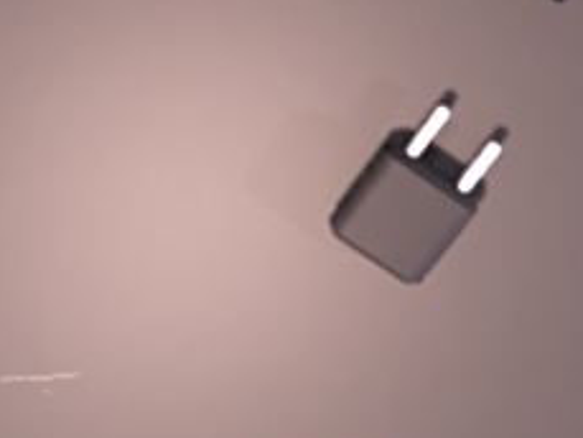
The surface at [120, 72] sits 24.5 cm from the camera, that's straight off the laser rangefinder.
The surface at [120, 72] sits 24.5 cm from the camera.
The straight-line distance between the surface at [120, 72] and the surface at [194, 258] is 5.1 cm.
